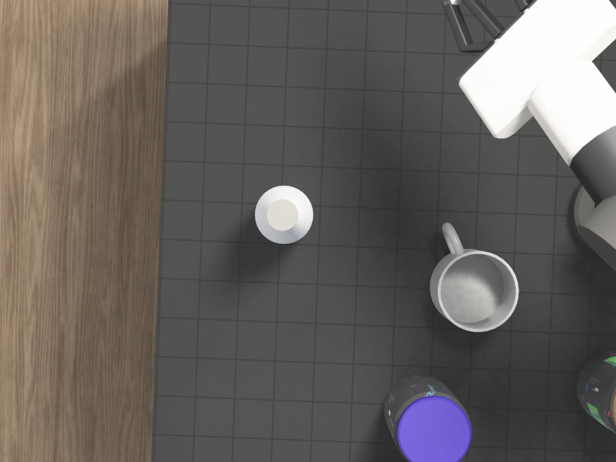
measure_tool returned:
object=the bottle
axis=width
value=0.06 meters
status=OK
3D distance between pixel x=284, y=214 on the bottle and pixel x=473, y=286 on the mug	0.33 meters
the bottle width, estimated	0.06 meters
